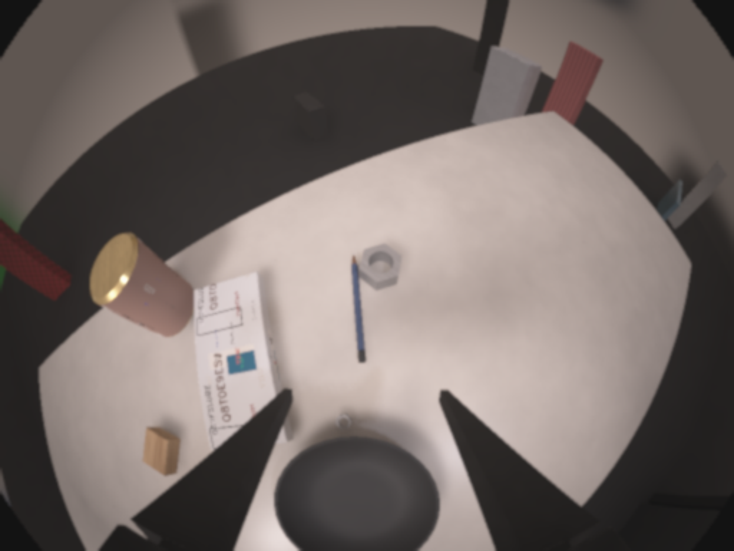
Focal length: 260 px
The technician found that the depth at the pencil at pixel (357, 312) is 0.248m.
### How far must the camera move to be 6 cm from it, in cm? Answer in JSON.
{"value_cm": 18.8}

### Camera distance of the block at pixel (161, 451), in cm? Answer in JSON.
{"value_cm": 16.3}

